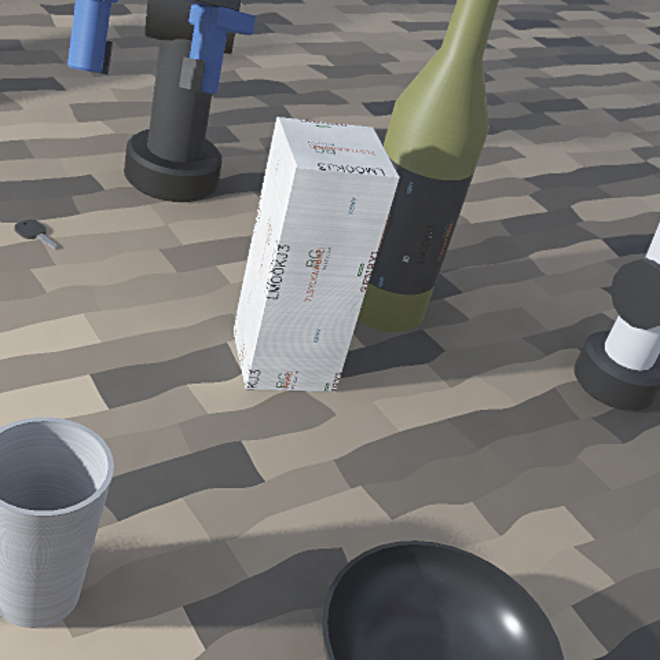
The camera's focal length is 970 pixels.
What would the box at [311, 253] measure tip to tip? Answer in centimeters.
20.3
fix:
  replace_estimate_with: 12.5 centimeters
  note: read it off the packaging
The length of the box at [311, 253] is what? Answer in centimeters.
12.5
